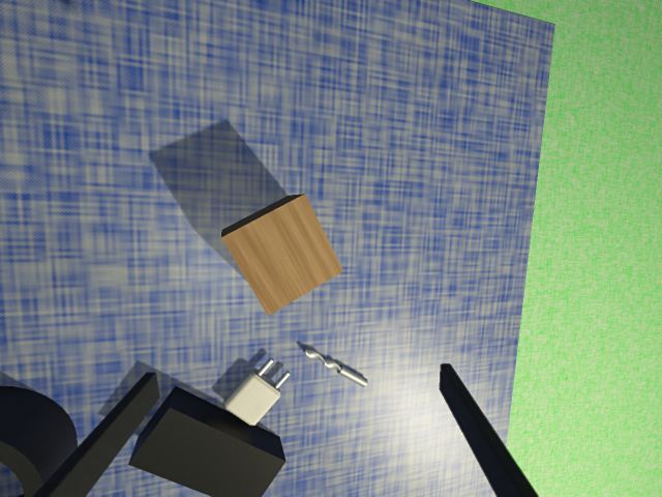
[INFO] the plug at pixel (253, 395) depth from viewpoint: 10.5 inches
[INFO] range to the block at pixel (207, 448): 9.6 inches
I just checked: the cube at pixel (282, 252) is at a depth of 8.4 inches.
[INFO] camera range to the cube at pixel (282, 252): 8.4 inches
